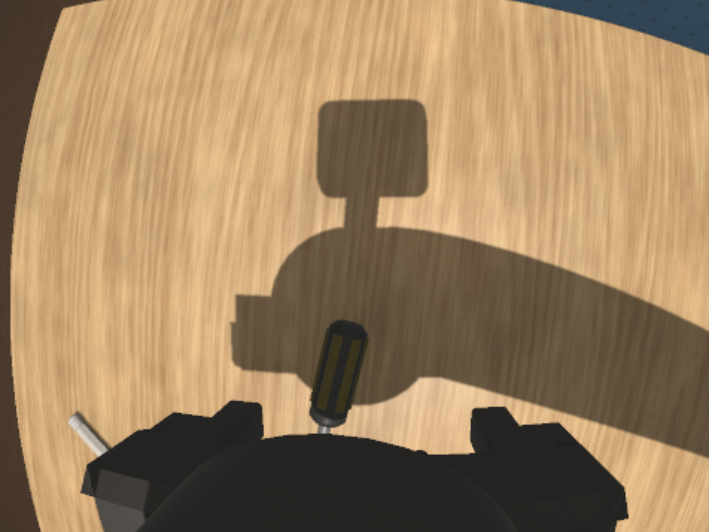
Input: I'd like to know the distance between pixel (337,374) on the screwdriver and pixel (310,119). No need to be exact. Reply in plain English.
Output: Estimated: 13 cm.
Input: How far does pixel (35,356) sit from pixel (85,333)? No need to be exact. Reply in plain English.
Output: About 6 cm, straight-line.
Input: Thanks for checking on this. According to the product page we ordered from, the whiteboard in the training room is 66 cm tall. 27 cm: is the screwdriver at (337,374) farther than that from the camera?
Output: Nope
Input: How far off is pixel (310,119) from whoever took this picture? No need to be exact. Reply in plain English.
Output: It's about 21 cm away.
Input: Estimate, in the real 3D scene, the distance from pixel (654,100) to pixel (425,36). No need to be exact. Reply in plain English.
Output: 14 cm
